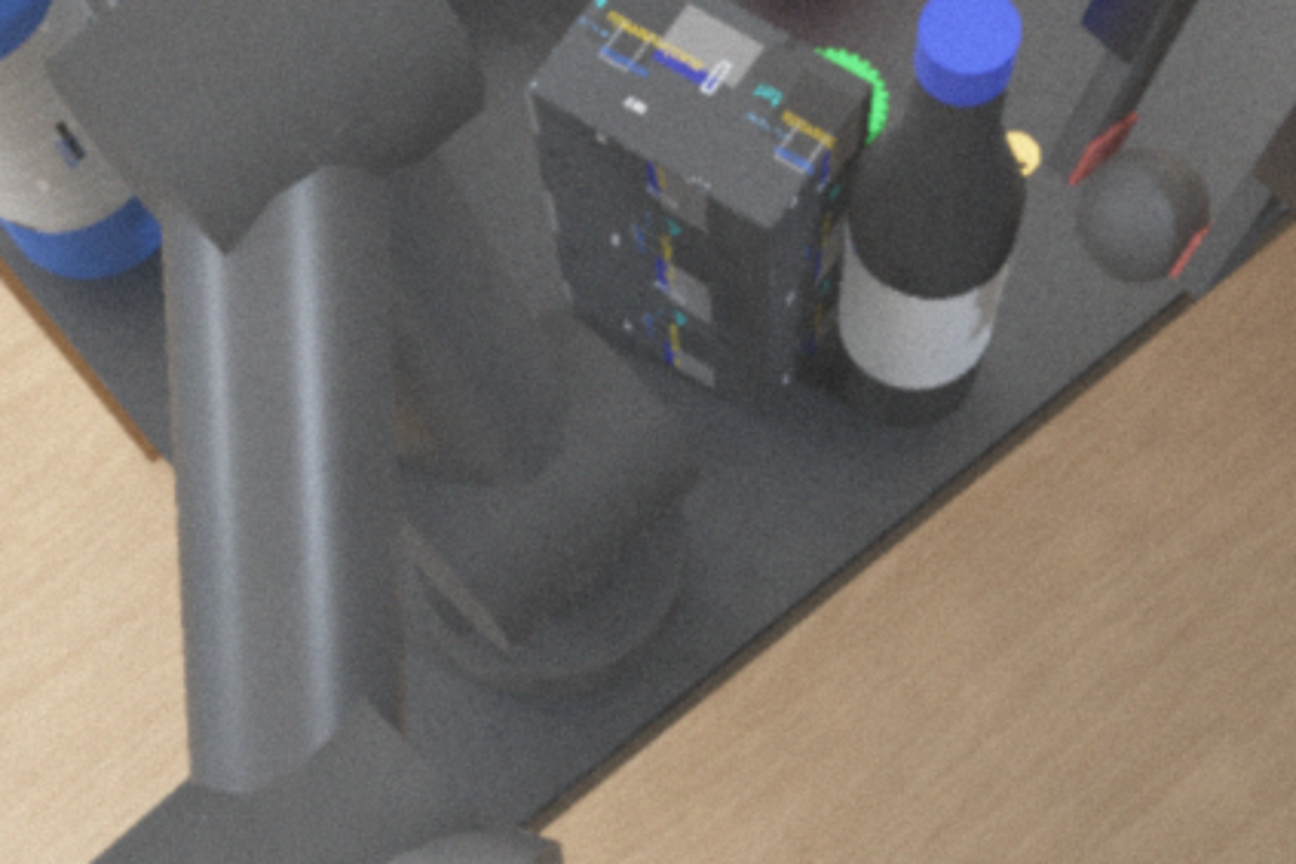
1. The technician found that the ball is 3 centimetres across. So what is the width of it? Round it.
3 centimetres
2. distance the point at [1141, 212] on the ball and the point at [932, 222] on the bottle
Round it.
around 6 centimetres
